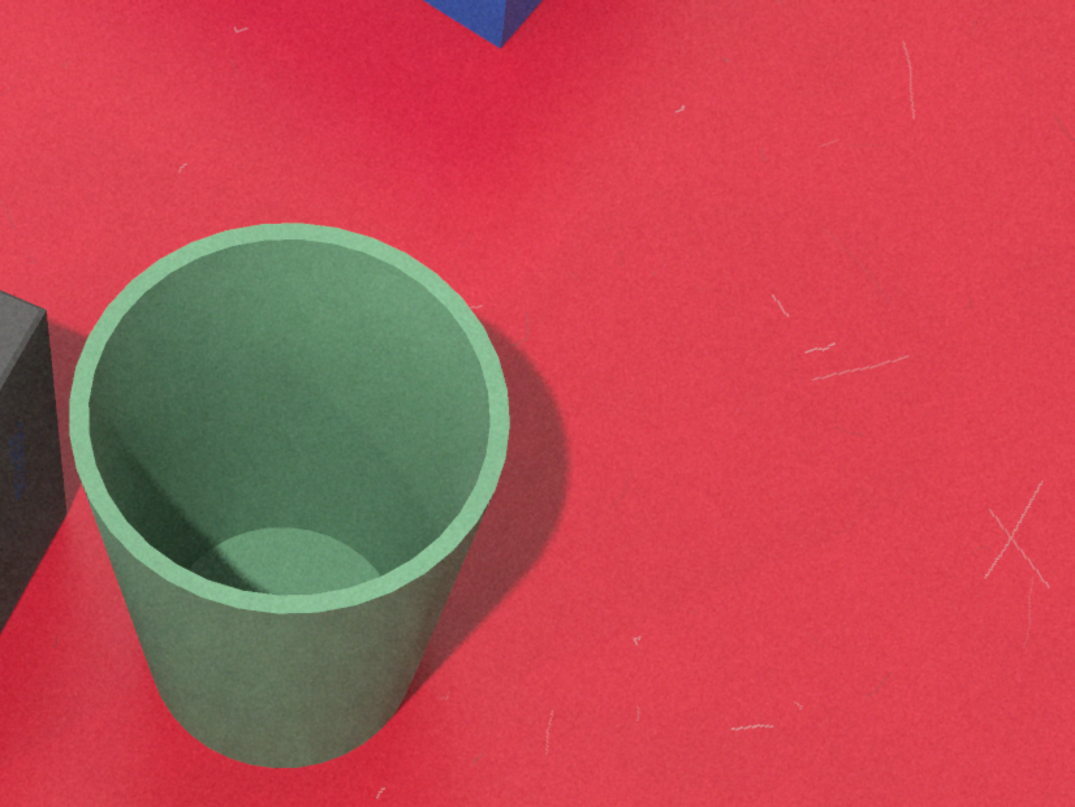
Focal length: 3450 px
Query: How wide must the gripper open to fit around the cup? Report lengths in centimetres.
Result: 6.5 cm
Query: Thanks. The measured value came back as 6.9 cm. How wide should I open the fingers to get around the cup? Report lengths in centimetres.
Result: 6.9 cm
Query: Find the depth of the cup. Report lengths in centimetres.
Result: 63.5 cm
